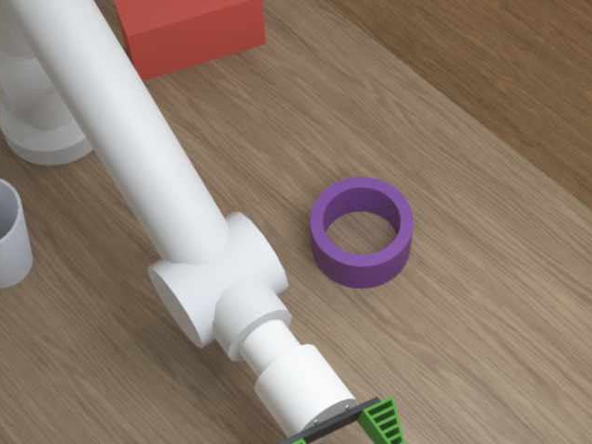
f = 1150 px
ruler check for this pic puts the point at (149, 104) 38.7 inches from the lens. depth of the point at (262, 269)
It's 40 inches away.
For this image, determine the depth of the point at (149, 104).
38.7 inches from the camera.
